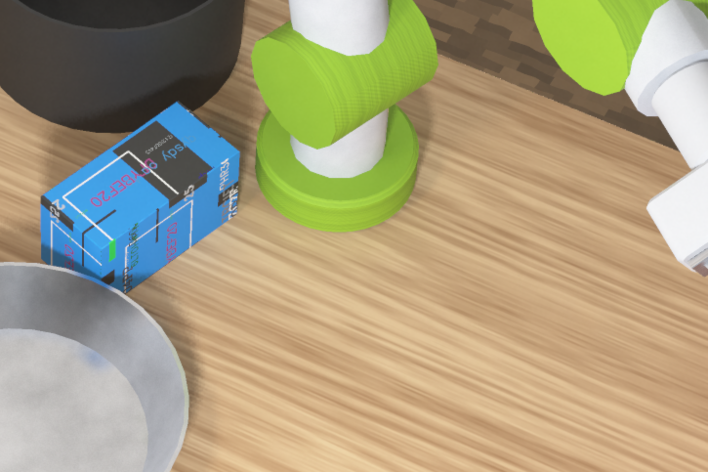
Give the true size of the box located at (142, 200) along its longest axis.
0.5 feet
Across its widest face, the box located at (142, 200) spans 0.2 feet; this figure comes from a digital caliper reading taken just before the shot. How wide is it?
0.2 feet
